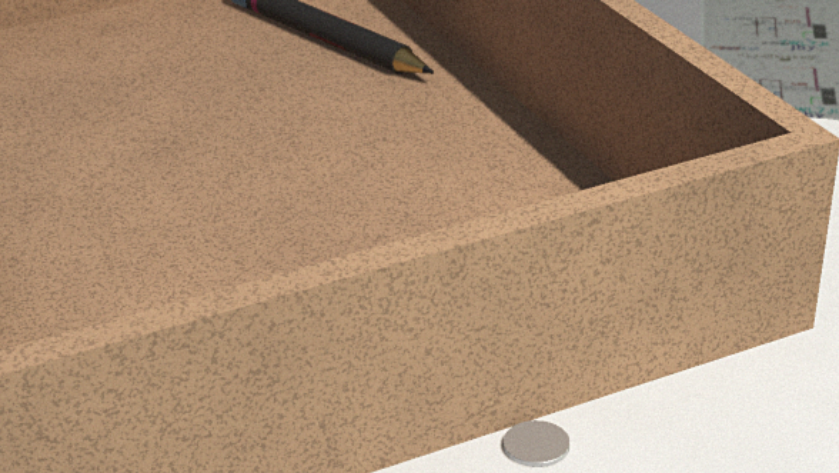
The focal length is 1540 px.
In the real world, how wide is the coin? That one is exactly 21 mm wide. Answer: 21 mm
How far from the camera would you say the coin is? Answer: approx. 494 mm
